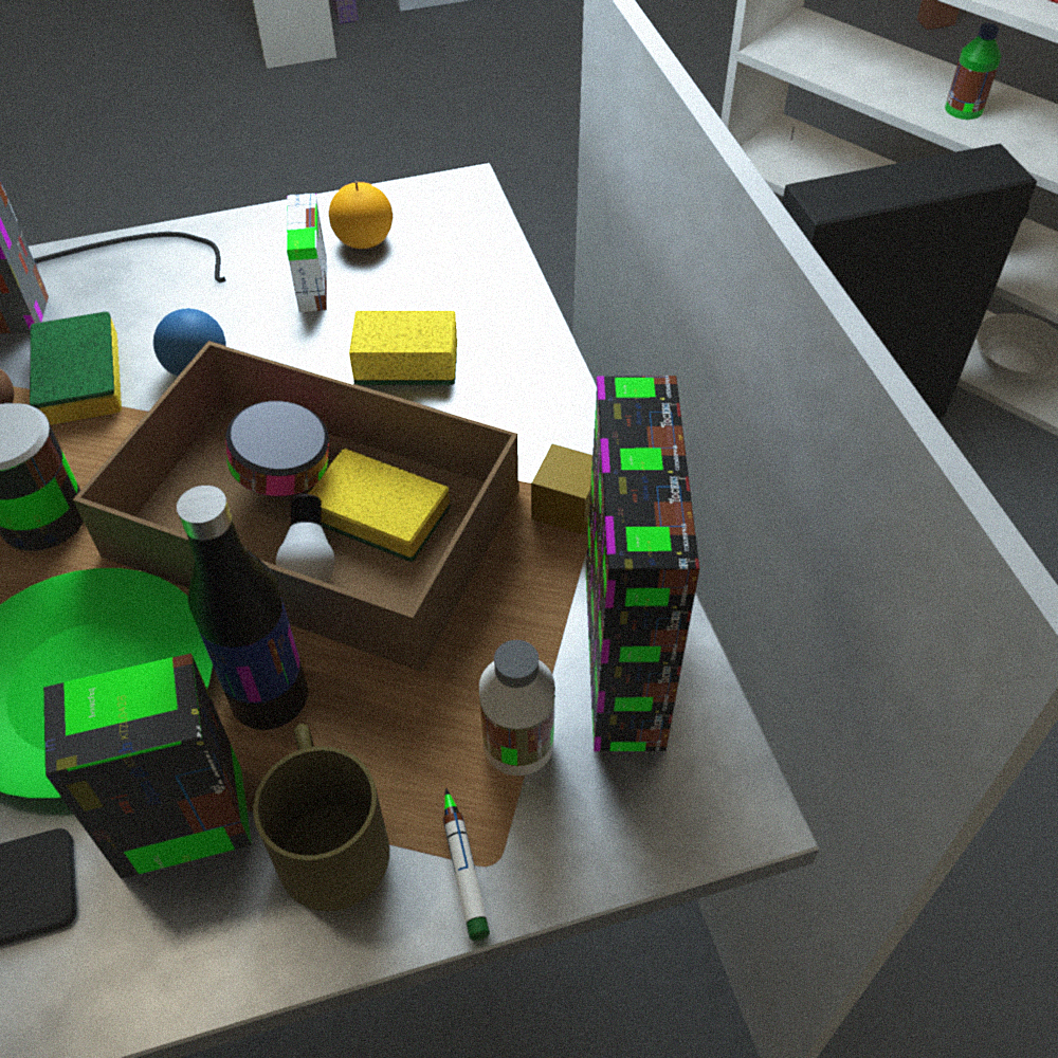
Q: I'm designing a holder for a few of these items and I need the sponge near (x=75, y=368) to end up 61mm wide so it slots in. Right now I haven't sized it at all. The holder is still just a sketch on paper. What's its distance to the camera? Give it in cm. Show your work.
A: True size ≈ 8.1 cm
Edge pixels: (29, 376), (119, 361)
Size in pixels = sqrt((119 - 29)^2 + (376 - 361)^2) = 91 px
Focal length ≈ 1160 px
Distance = focal length * true size / size in pixels = 1160 * 8.1 / 91 = 103.3 cm
